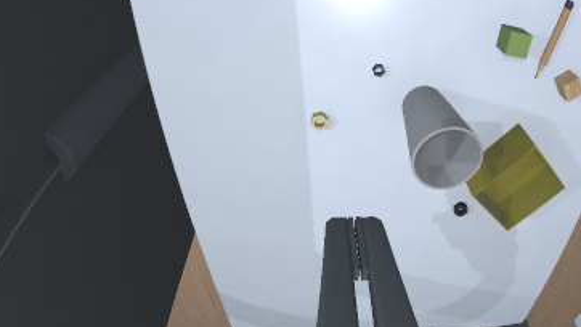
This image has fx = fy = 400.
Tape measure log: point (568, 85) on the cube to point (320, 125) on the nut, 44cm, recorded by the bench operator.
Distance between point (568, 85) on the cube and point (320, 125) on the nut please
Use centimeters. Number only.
44
